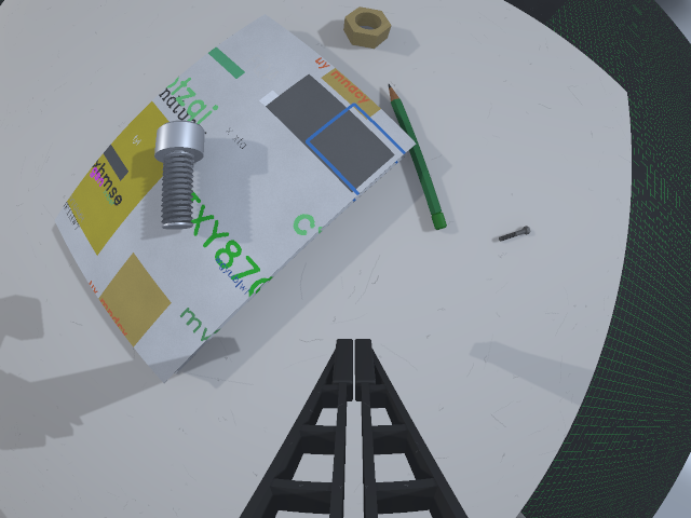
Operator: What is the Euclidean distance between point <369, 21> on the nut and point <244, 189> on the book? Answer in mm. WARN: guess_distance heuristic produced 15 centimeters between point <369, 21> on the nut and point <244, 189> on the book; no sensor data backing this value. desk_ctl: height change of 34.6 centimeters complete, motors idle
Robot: 140
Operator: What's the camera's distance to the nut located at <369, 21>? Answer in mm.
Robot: 158
